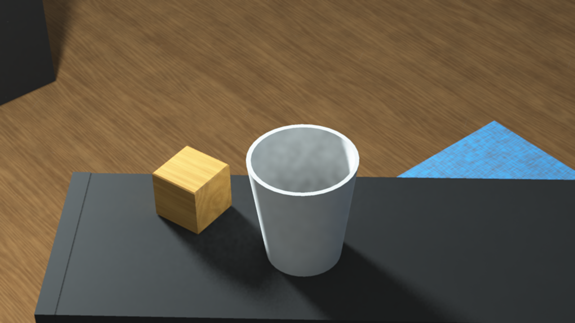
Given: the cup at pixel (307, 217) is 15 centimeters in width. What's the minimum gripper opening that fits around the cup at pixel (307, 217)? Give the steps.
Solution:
Actual span = 15.0 cm (from the question)
There's nothing to calculate: the width is 15.0 cm.
